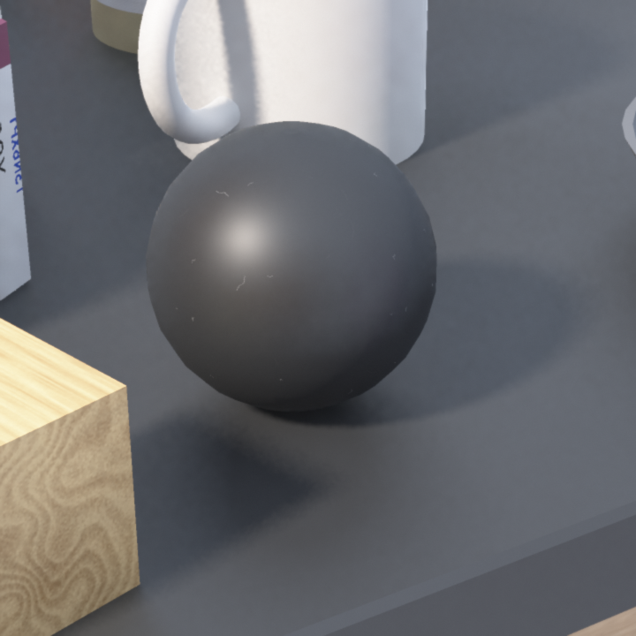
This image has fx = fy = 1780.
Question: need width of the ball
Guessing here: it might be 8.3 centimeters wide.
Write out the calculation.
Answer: Distance from the camera ~ 39.9 cm
Endpoints: (147, 266), (435, 266)
Size in the image = 435 - 147 = 288 px
True size = distance from the camera * size in the image / focal length = 39.9 * 288 / 1780 = 6.5 cm
